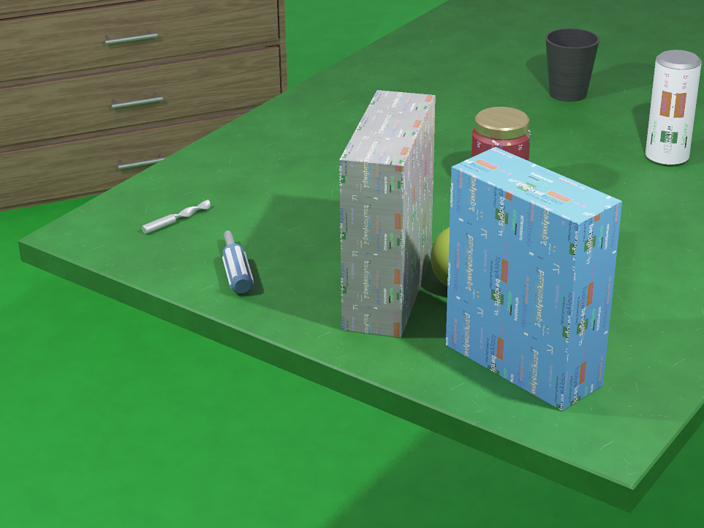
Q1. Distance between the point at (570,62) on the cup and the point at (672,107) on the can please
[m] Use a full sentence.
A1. From the point at (570,62) on the cup to the point at (672,107) on the can it is 0.21 meters.

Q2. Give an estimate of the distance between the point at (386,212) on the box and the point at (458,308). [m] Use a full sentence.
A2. A straight line from the point at (386,212) on the box to the point at (458,308) would be 0.12 meters long.

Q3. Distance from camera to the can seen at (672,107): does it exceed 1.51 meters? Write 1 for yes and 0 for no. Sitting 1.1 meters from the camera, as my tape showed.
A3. 0

